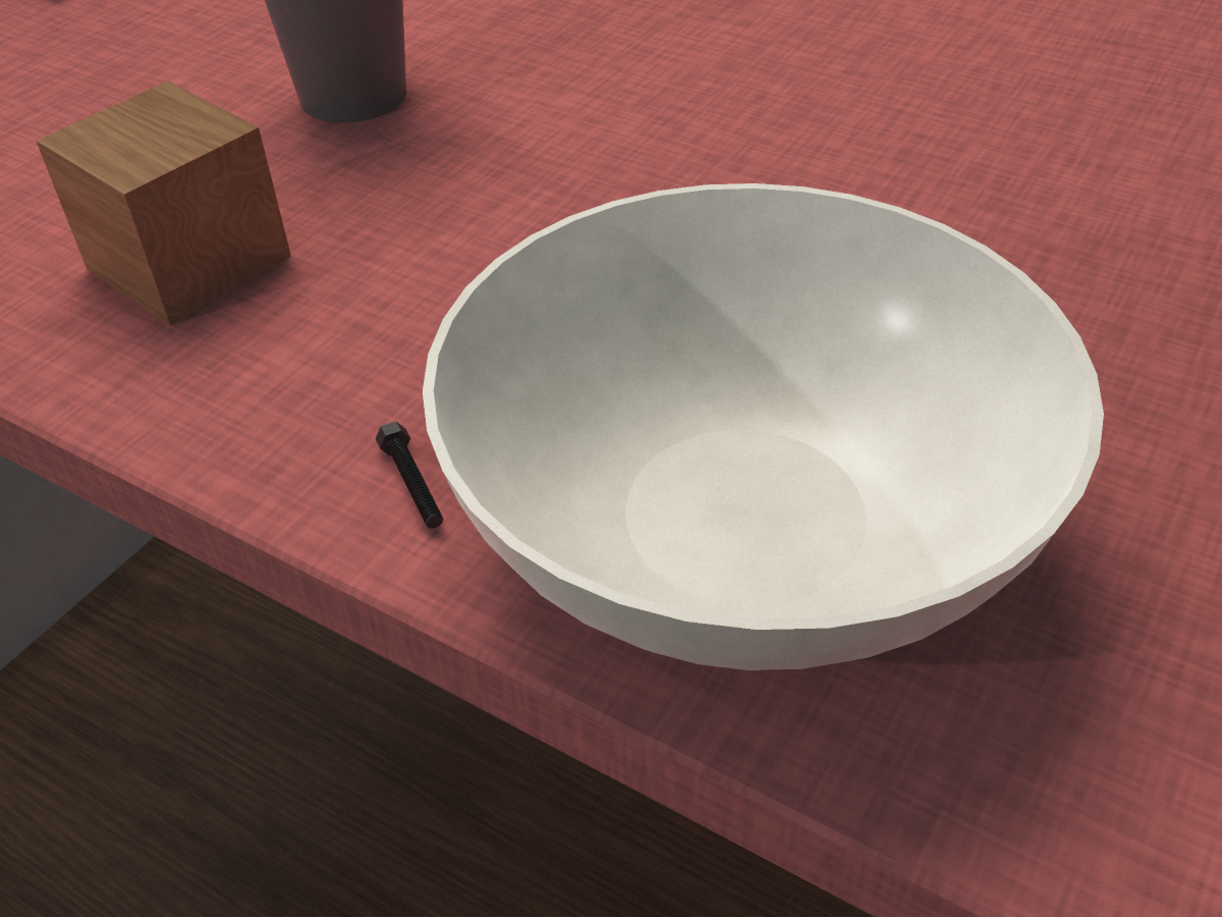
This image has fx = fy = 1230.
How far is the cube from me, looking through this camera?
It's 44cm away.
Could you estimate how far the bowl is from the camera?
I'd estimate 41.3cm.
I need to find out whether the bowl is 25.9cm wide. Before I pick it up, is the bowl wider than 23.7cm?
No.
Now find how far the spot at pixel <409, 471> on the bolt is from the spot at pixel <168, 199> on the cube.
Just about 14.1cm.
